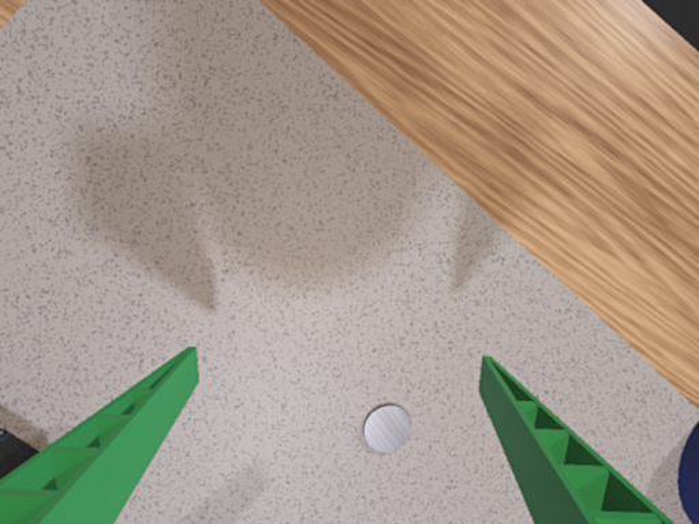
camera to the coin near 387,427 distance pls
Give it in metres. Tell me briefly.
About 0.198 m from the camera.
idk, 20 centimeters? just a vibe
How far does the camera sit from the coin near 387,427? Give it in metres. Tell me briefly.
The coin near 387,427 sits about 0.198 m away.
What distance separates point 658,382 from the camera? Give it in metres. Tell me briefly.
The depth is 0.218 m.
